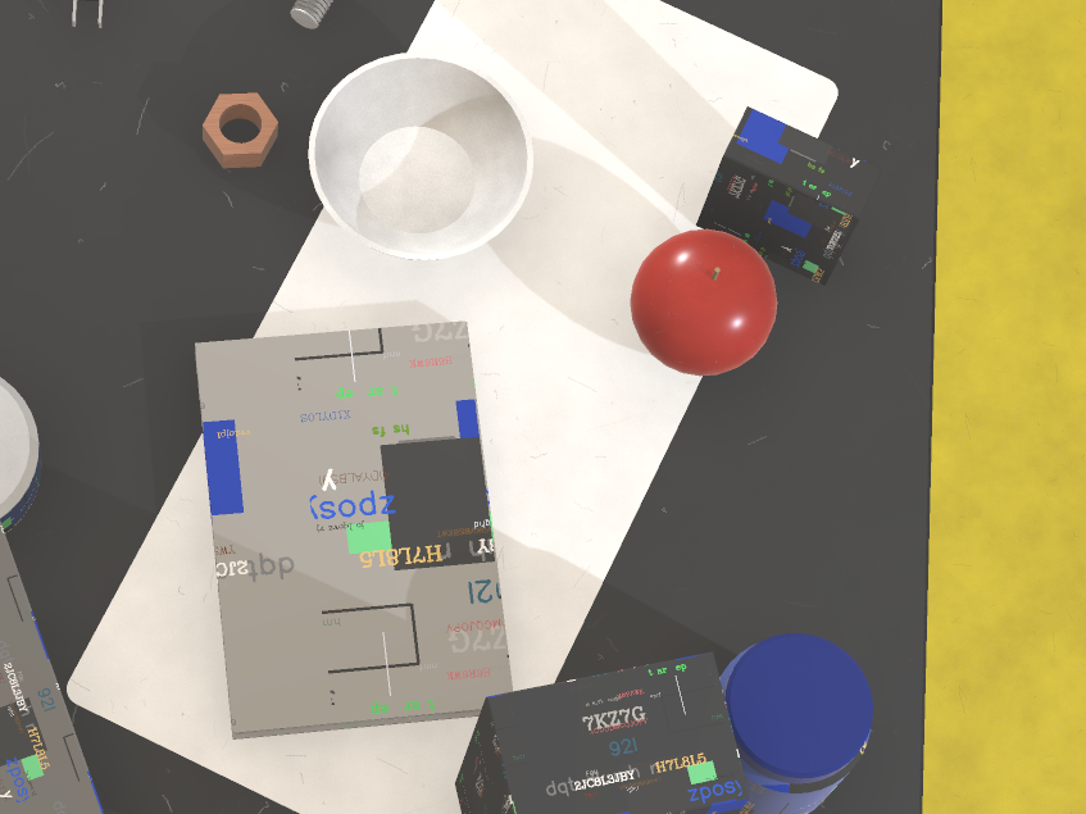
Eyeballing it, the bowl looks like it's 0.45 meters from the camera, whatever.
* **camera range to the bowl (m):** 1.54
